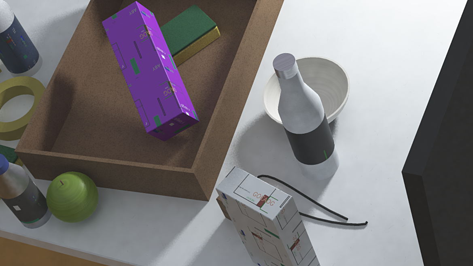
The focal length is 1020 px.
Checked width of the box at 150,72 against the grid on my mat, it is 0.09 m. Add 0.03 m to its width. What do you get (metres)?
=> 0.12
